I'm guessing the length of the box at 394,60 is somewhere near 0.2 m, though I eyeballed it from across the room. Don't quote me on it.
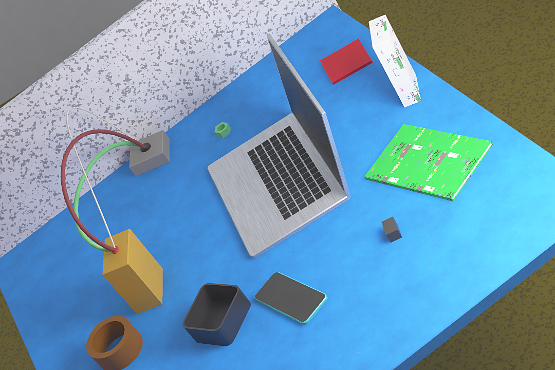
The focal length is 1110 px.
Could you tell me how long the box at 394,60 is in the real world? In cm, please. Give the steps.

Distance ≈ 228.4 cm
Endpoints: (373, 19), (415, 103)
Size in the image = √((415 − 373)² + (103 − 19)²) = 94 px
Real size = distance × size in the image ÷ focal length = 228.4 × 94 ÷ 1110 = 19.3 cm
